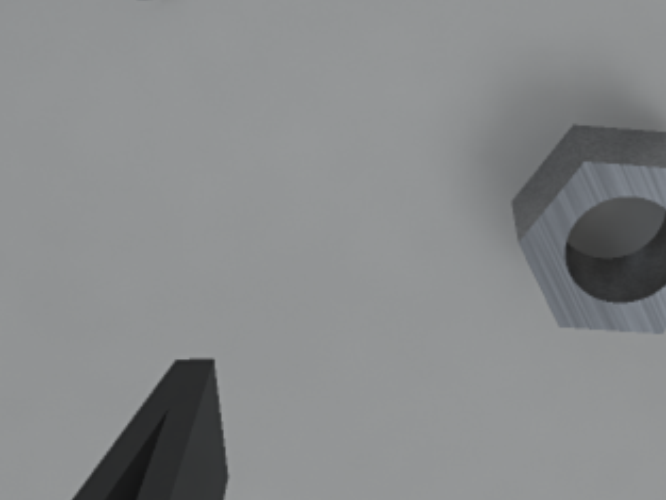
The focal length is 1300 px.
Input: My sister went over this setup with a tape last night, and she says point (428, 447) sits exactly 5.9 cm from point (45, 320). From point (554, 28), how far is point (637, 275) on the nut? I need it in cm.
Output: 3.6 cm
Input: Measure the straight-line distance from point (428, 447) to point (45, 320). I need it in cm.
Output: I get 5.9 cm.
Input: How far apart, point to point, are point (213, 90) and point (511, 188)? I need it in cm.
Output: 4.2 cm
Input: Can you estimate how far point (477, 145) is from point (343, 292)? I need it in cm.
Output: It comes to 2.9 cm.
